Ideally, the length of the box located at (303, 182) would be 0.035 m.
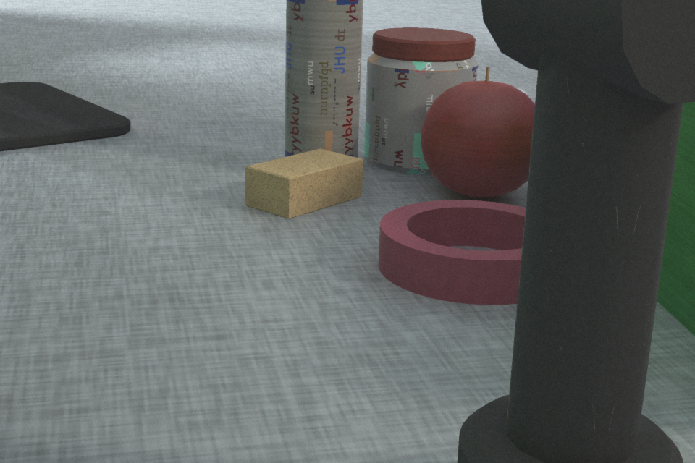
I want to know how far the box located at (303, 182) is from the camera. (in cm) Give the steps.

Real size: about 8.1 cm
Opposite edges: (245, 197), (362, 169)
Apparent size = sqrt((362 - 245)^2 + (197 - 169)^2) = 120 px
Focal length: about 1040 px
Distance = focal length * real size / apparent size = 1040 * 8.1 / 120 = 70.2 cm
